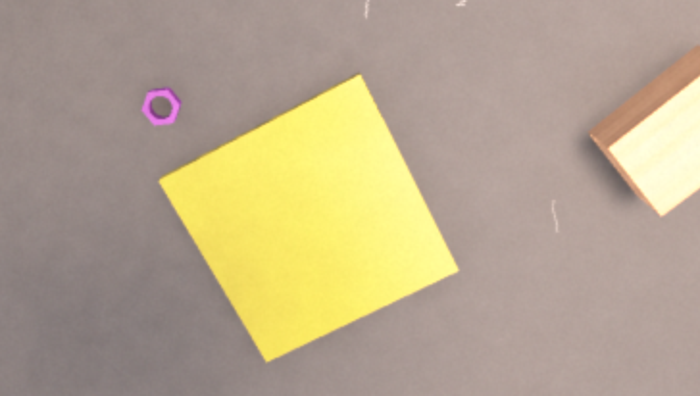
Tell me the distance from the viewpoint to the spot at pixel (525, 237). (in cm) 29.4 cm.
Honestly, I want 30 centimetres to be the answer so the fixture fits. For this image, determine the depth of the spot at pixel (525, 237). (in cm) 29.4 cm.
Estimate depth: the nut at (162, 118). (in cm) 27.8 cm.
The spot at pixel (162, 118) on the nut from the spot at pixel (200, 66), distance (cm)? 1.9 cm.
